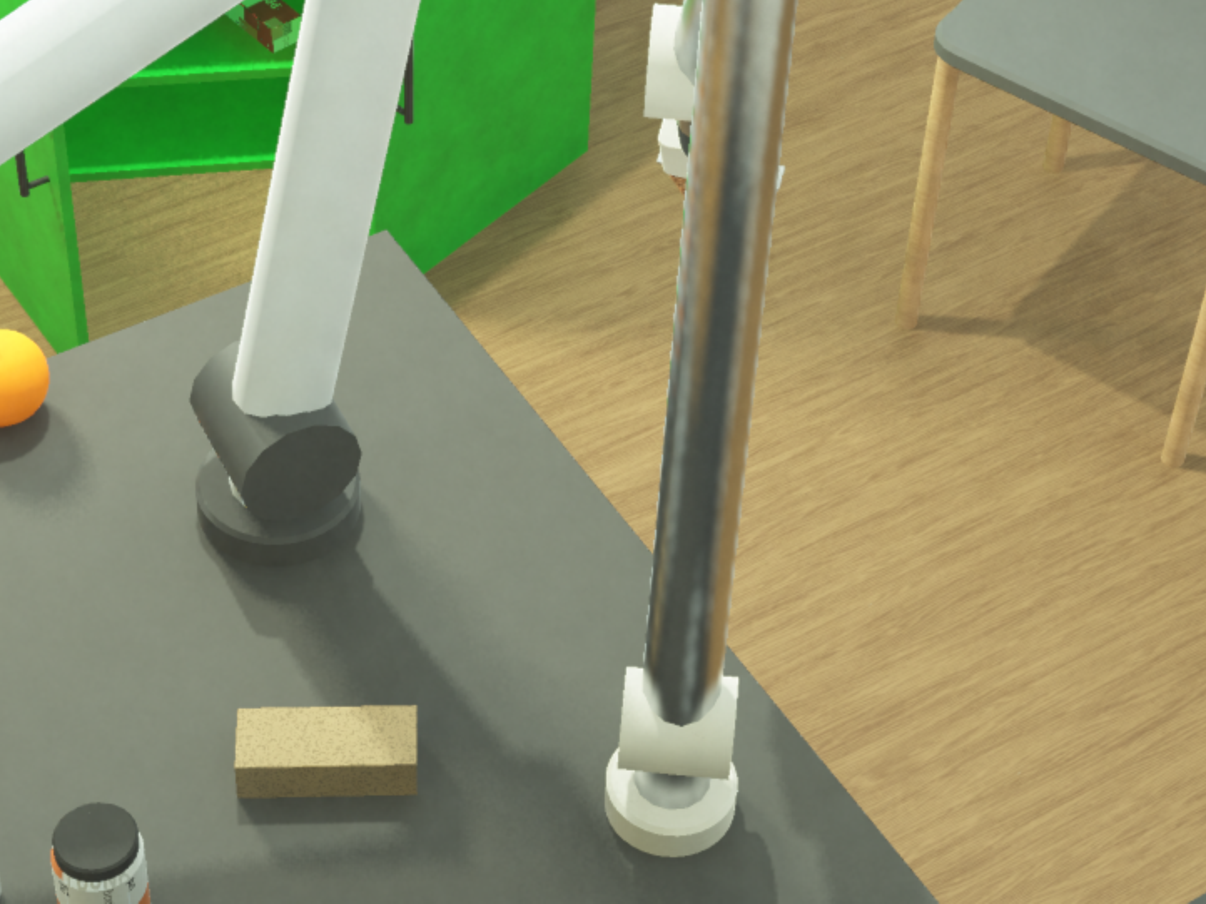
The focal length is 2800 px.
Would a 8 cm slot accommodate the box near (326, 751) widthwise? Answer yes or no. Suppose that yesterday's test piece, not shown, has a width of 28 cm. Yes.
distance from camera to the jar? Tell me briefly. Close to 196 cm.
